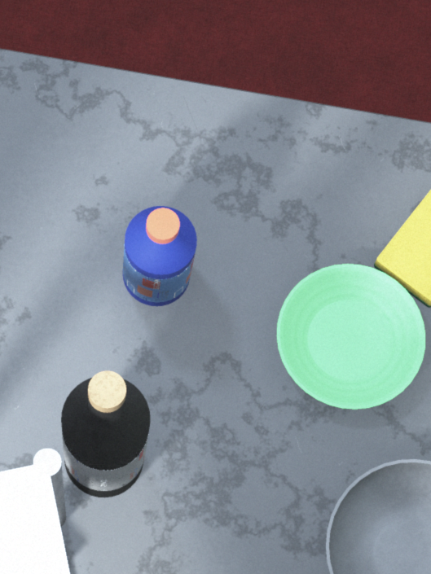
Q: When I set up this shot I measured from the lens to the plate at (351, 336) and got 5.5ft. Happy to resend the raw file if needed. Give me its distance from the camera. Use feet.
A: 5.5ft
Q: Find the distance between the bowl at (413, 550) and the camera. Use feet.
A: 5.3ft
